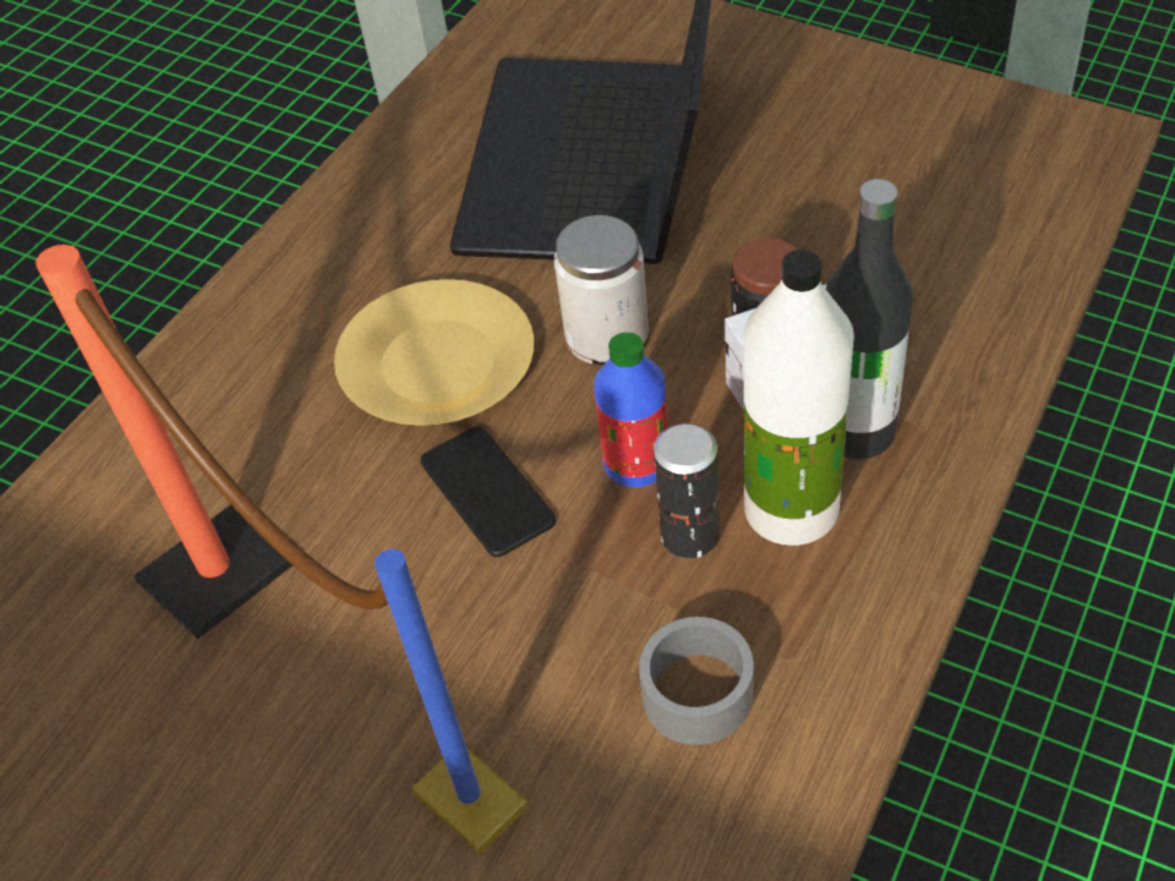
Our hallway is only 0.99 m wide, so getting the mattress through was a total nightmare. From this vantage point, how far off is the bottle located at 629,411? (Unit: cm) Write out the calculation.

Actual span ≈ 6.0 cm
Opposite edges: (597, 412), (666, 406)
Span in the image = sqrt((666 - 597)^2 + (412 - 406)^2) = 69 px
Focal length ≈ 1450 px
Depth = focal length * actual span / span in the image = 1450 * 6.0 / 69 = 126.1 cm
